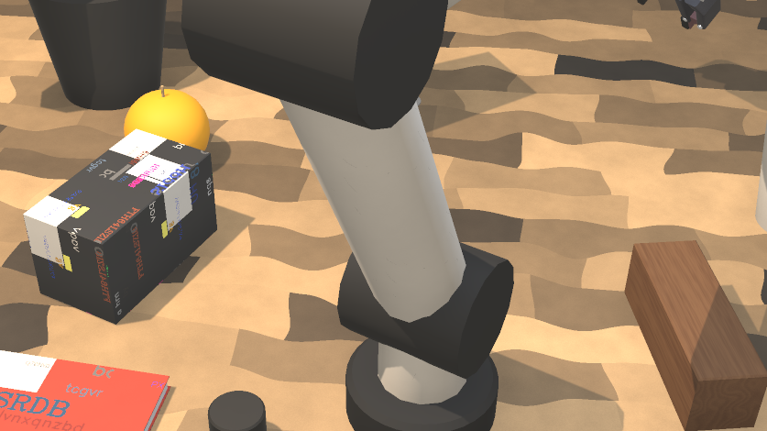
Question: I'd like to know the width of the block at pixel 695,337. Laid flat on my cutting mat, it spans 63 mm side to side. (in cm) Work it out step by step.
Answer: Real span = 6.3 cm (as stated)
Answer: 6.3 cm
